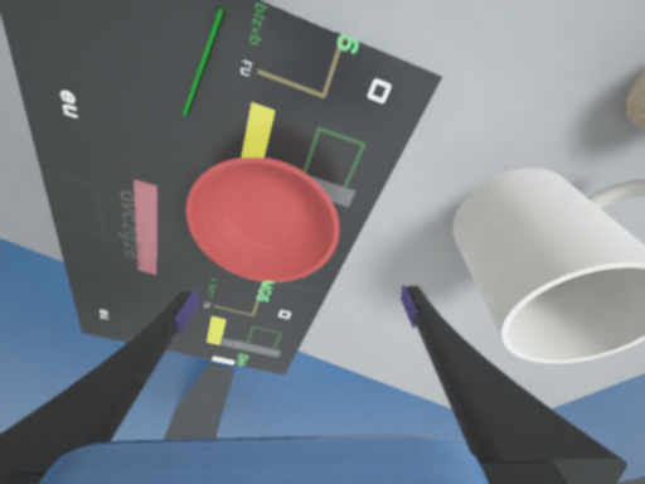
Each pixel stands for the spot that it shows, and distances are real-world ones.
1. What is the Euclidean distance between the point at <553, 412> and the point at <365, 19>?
Just about 0.17 m.
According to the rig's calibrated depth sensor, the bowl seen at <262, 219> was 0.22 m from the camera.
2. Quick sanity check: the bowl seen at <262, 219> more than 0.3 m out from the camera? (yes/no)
no
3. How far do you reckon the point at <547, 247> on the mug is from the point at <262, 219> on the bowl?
It comes to 0.17 m.
